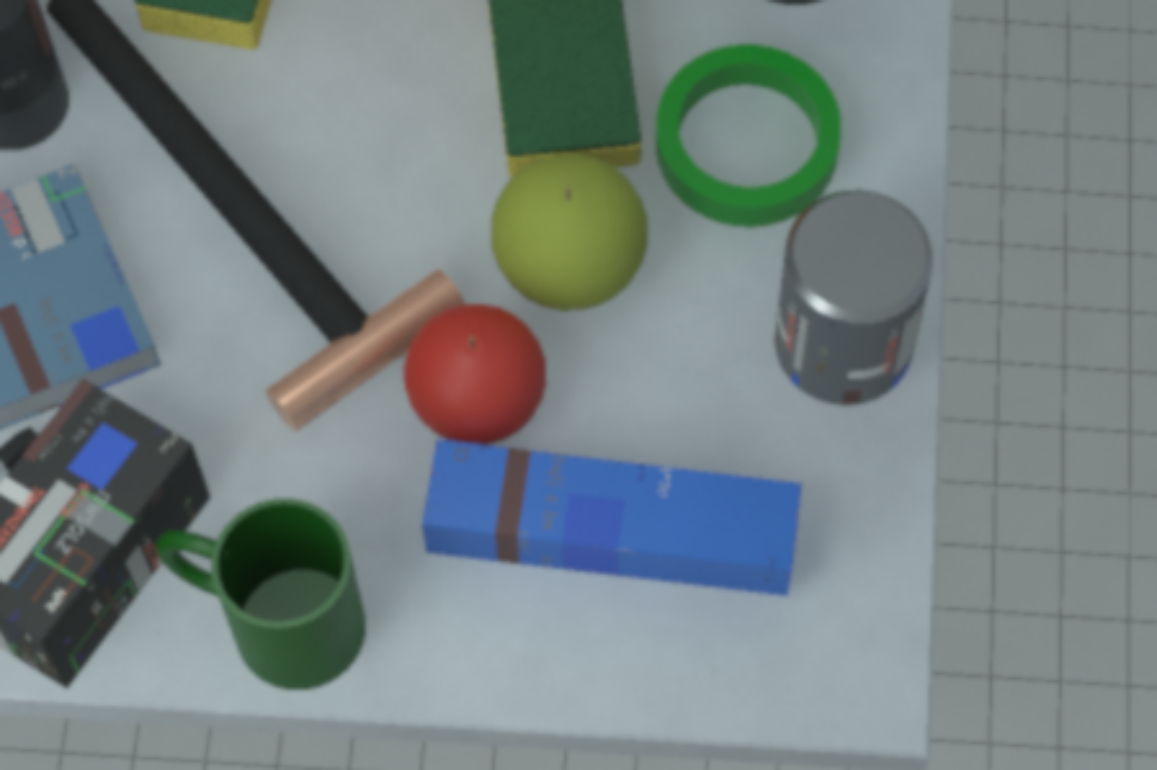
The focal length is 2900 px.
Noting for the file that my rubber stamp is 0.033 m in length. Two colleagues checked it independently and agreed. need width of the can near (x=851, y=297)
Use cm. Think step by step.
Distance ≈ 143.5 cm
Edges: (781, 286), (921, 309)
Apparent size = √((921 - 781)² + (309 - 286)²) = 142 px
Real size = distance · apparent size / focal length = 143.5 · 142 / 2900 = 7.0 cm
